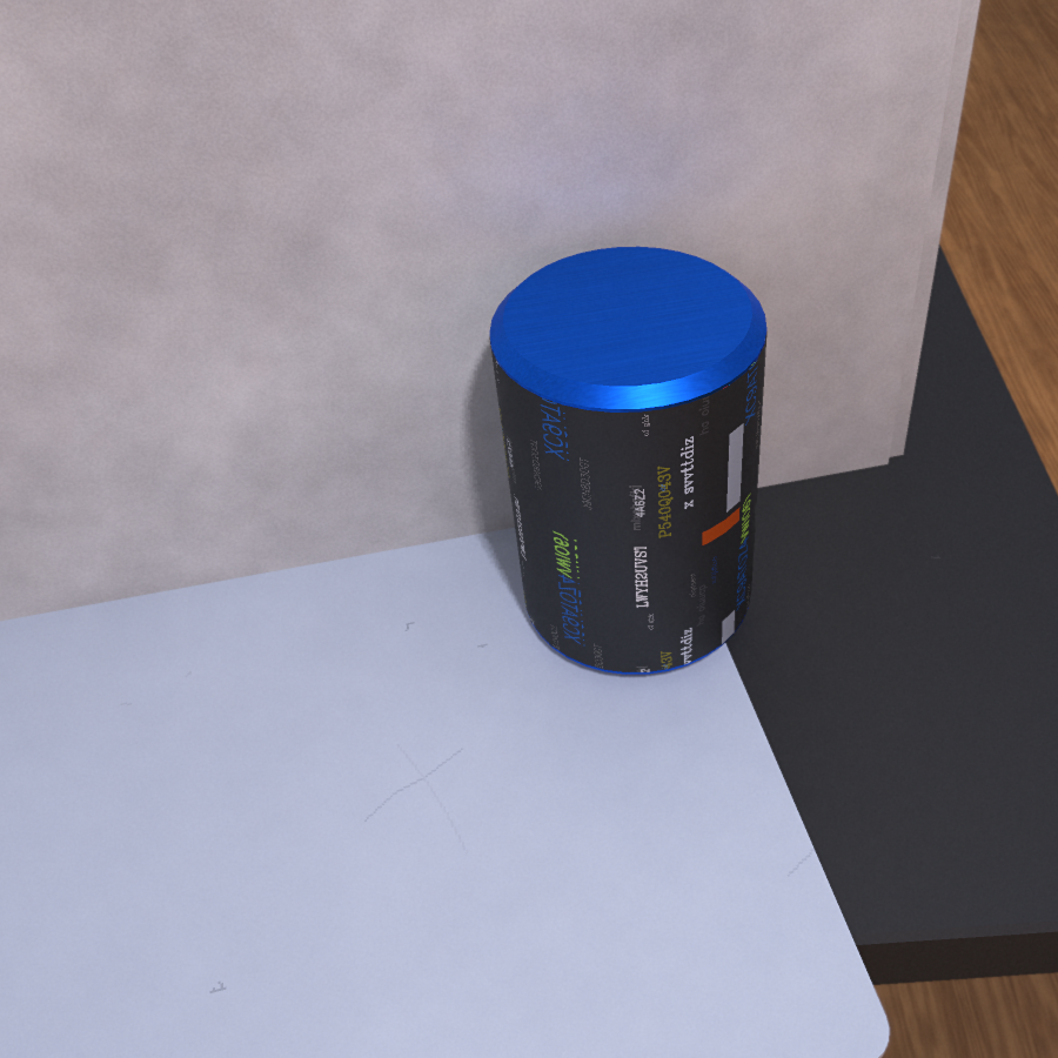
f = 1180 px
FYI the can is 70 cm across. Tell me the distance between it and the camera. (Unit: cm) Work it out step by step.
70 cm can't be right, so I'll go by the picture.
Real size: about 7.0 cm
Edges: (508, 477), (759, 443)
Apparent size = sqrt((759 - 508)^2 + (477 - 443)^2) = 253 px
Distance from the camera = focal length * real size / apparent size = 1180 * 7.0 / 253 = 32.6 cm
